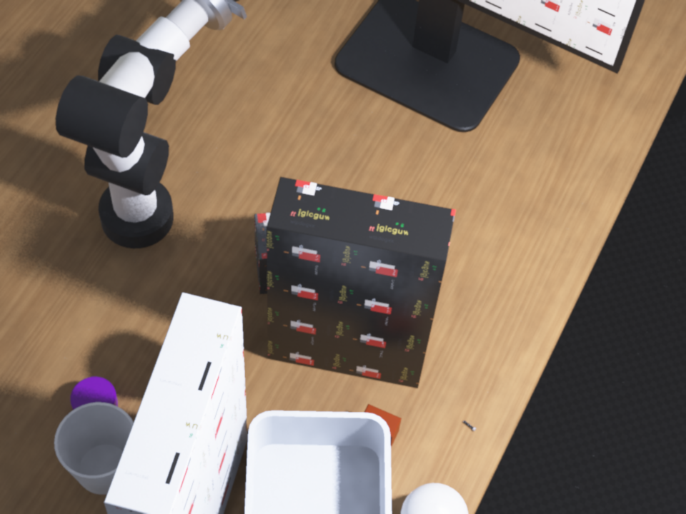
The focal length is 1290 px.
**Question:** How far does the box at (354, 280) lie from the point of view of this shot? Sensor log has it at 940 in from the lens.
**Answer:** It looks closer to 52.5 in, so I'd double-check that 940 in.

